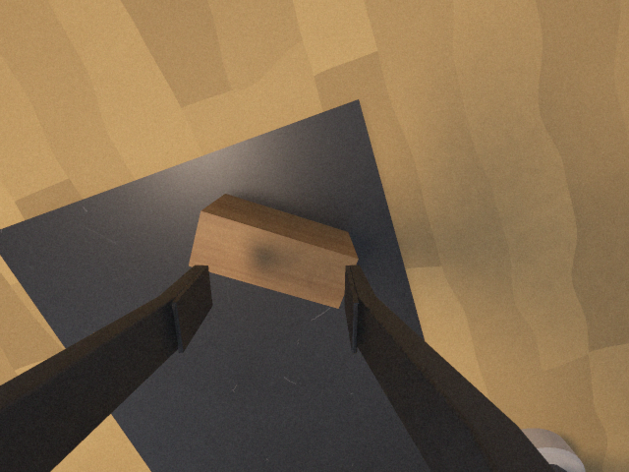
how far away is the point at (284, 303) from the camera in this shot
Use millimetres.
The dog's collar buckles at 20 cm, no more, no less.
I'd say 256 mm.
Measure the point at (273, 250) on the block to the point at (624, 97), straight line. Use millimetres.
Roughly 255 mm.
